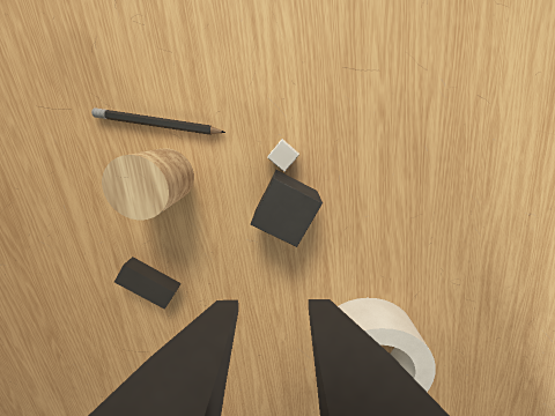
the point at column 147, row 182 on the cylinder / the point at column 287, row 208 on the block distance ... 4.4 in
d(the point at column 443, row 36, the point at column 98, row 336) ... 18.9 in
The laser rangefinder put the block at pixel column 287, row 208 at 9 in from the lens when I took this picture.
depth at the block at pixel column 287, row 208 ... 9 in
